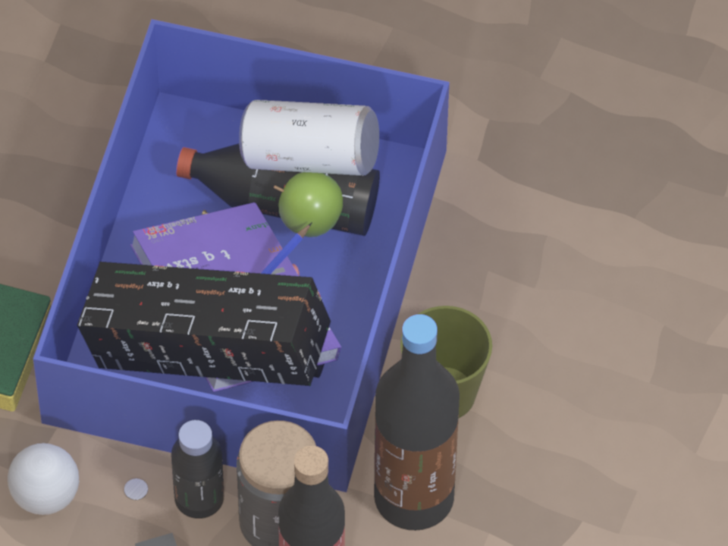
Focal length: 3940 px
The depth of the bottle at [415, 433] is 3.54 m.
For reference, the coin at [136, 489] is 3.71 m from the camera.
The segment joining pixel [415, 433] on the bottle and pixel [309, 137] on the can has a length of 0.35 m.
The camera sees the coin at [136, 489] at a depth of 3.71 m.
